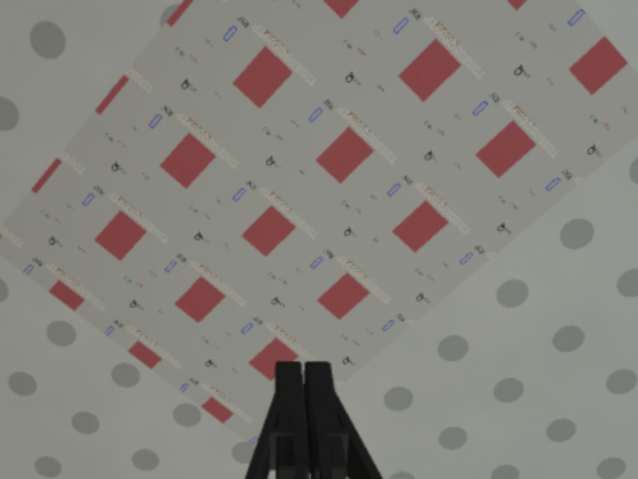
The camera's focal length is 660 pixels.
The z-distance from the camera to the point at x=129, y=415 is 40.4 cm.
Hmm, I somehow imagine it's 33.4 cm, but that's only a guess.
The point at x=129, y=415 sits 40.4 cm from the camera.
